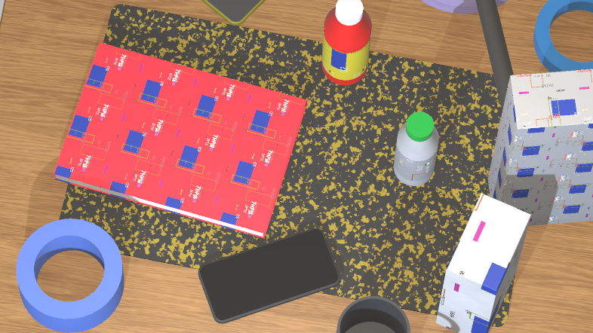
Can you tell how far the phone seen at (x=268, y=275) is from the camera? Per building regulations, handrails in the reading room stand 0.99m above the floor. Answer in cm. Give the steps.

Real size ≈ 7.0 cm
Endpoints: (259, 245), (278, 304)
Size in pixels = sqrt((278 - 259)^2 + (304 - 245)^2) = 62 px
Focal length ≈ 2840 px
Distance from the camera = focal length * real size / size in pixels = 2840 * 7.0 / 62 = 320.6 cm
